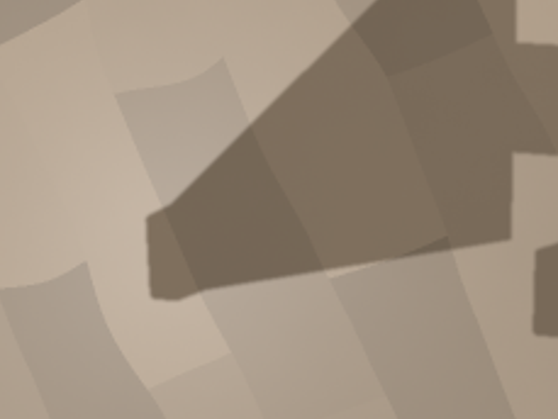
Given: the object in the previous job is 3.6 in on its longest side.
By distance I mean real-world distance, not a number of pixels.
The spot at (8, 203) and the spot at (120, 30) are 2.3 in apart.
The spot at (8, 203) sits 10.1 in from the camera.
